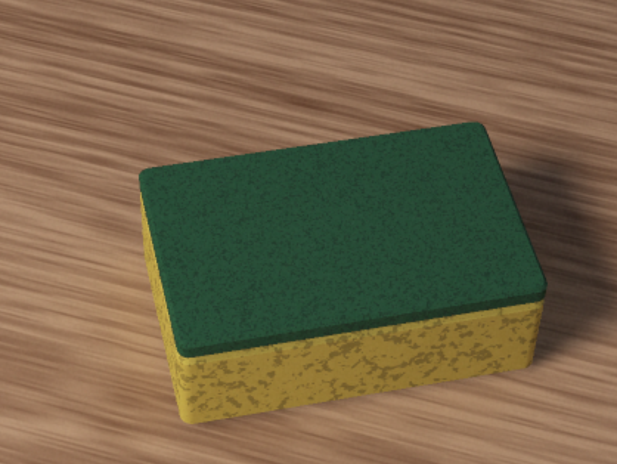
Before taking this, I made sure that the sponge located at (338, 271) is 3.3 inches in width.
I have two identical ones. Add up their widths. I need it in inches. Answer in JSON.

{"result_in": 6.6}

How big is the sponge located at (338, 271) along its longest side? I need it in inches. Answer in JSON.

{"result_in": 4.7}

